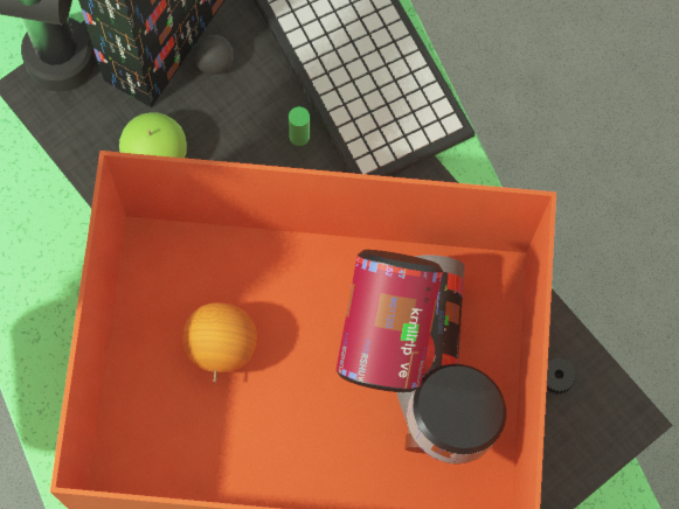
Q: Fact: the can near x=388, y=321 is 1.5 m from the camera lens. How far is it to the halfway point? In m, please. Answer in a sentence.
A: Going by the figure you gave, it's 0.75 m.
